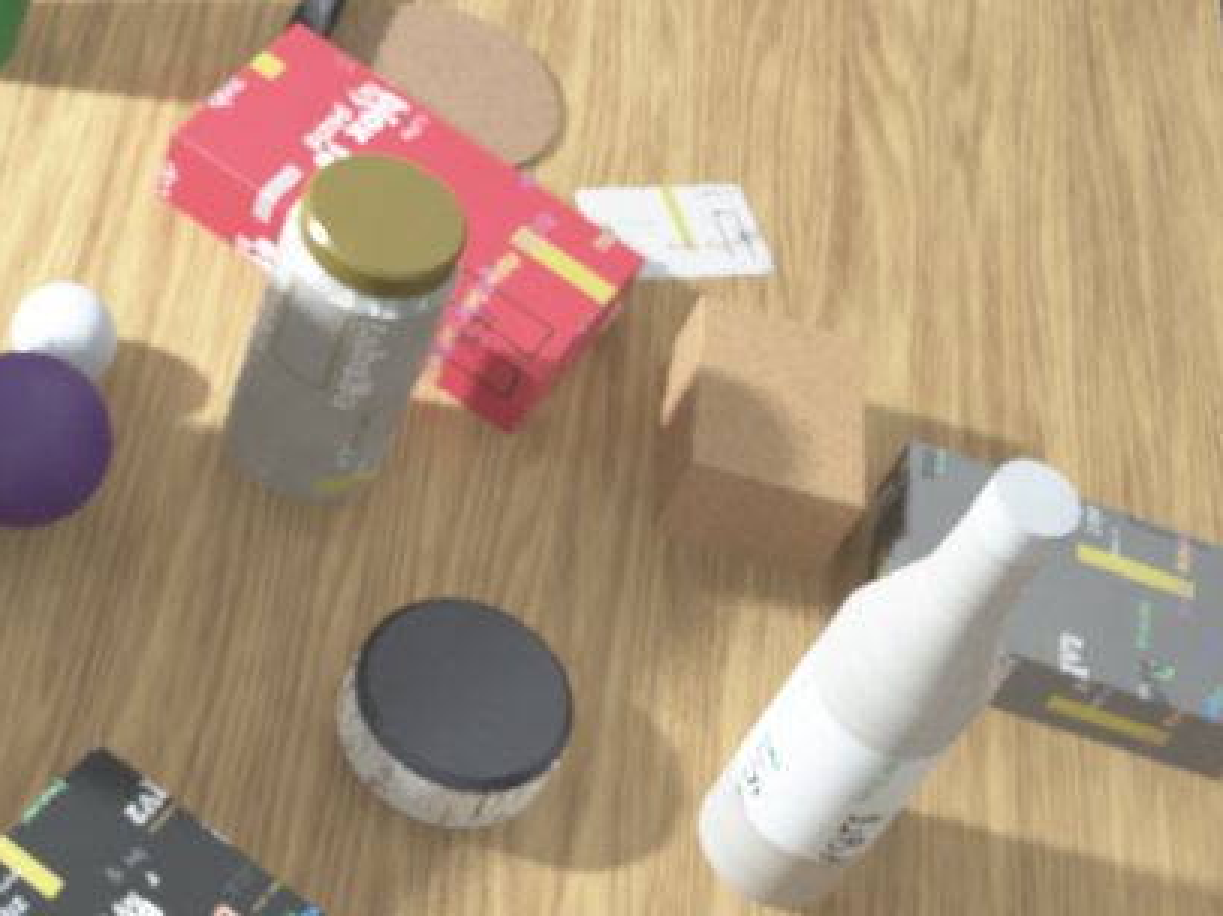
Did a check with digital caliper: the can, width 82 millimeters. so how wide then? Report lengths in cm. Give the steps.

True size ≈ 8.2 cm (your figure)
No estimate is needed, so the answer is 8.2 cm.
